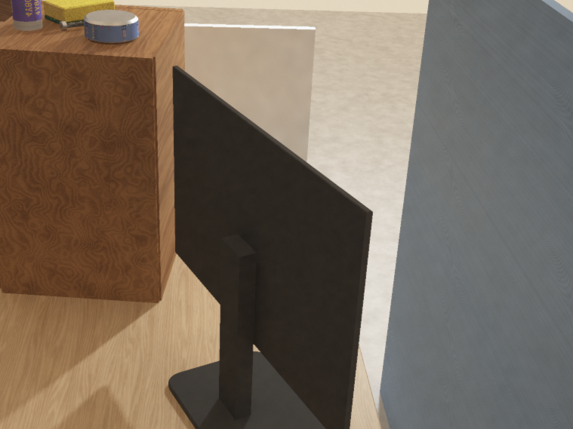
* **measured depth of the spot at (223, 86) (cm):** 212
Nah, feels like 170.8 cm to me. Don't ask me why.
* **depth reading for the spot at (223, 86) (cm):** 212
